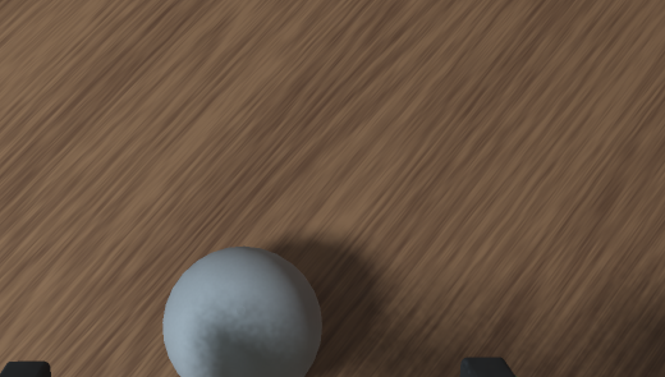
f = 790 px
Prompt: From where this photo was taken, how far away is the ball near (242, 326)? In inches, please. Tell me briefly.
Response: About 7 in from the camera.

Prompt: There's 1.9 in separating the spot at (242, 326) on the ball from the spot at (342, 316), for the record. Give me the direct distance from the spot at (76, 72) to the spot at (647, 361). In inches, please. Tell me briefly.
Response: 7.2 in

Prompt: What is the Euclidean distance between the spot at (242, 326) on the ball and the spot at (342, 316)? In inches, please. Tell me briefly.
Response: Straight line: 1.9 in.

